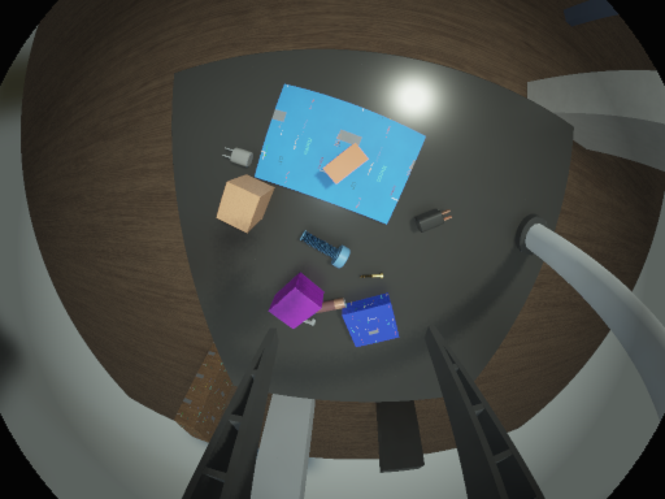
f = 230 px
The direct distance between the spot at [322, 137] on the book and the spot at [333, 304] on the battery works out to 30 cm.
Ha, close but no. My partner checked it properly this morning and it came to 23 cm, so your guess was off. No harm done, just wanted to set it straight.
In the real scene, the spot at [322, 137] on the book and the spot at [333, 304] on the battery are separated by 23 cm, point to point.
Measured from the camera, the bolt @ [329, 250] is 29 cm away.
